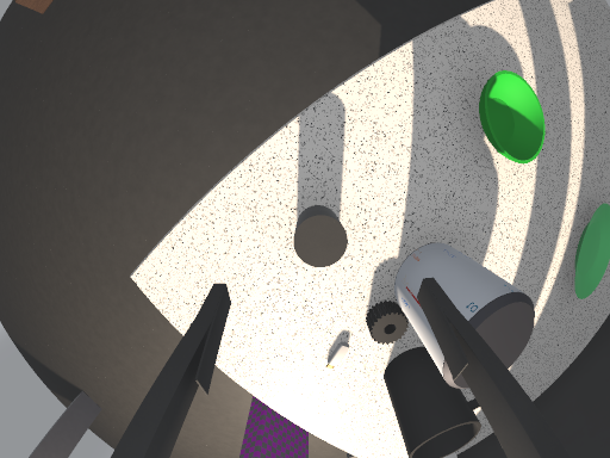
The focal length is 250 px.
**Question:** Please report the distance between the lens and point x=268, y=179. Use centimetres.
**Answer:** About 19.7 centimetres from the camera.

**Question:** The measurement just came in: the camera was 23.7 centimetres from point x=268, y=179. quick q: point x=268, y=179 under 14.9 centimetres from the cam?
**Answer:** No

